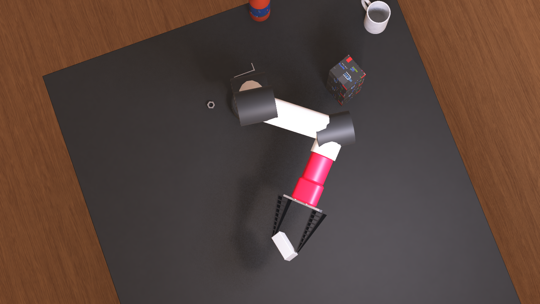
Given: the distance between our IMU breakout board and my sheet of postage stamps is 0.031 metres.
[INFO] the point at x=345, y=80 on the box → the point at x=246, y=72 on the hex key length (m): 0.34
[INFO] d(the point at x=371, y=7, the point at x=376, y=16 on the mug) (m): 0.07
